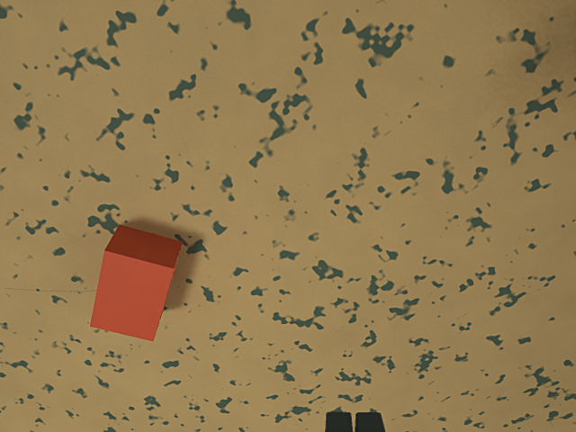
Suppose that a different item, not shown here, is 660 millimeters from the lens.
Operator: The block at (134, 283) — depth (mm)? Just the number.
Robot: 250
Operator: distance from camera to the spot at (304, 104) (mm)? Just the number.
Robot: 231
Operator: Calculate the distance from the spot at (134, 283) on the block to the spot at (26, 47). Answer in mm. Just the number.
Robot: 119
